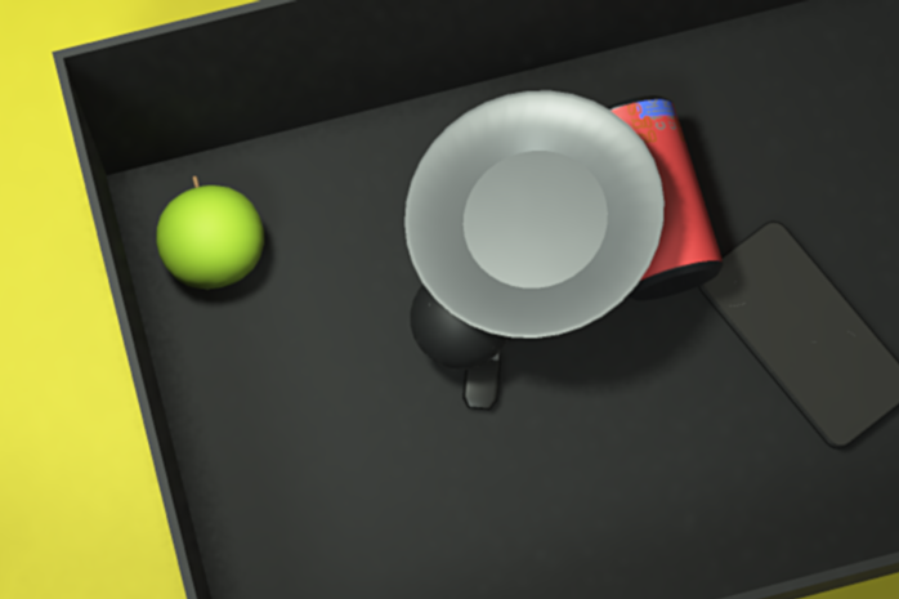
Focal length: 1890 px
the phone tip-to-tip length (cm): 15
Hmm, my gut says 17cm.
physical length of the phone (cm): 15
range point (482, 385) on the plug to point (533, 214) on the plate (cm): 12
